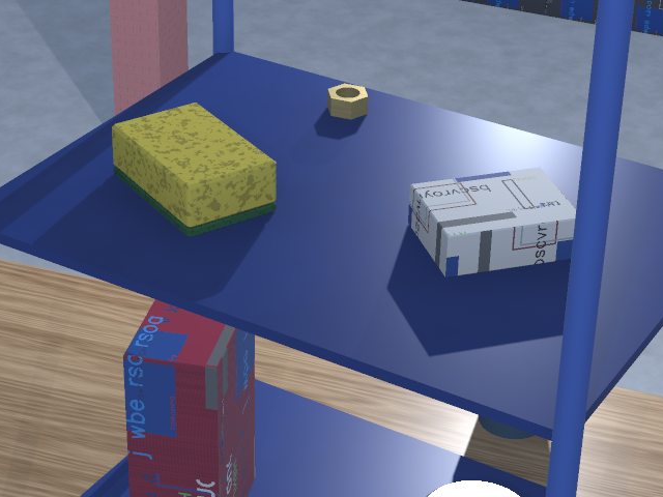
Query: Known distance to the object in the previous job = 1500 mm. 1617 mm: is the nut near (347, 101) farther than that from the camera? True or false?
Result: False.
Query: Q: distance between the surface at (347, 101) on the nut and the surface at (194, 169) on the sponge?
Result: 172 mm.
